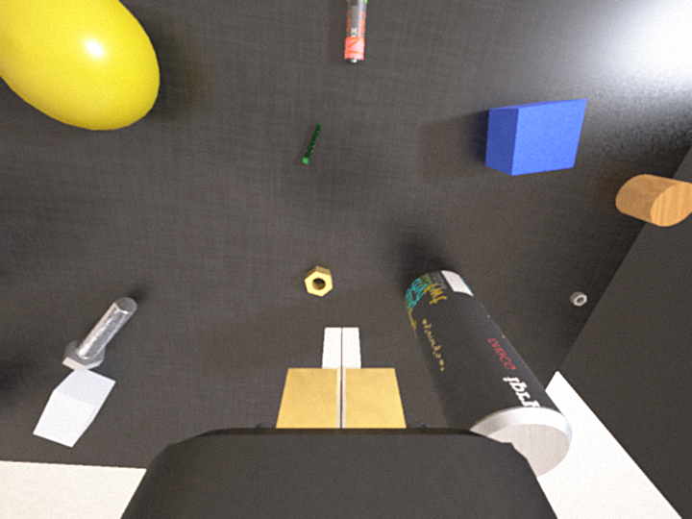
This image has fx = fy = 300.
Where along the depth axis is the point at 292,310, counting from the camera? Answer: Around 262 mm.
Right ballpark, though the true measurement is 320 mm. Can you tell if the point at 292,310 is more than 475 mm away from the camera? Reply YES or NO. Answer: NO.
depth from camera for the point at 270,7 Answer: 208 mm.
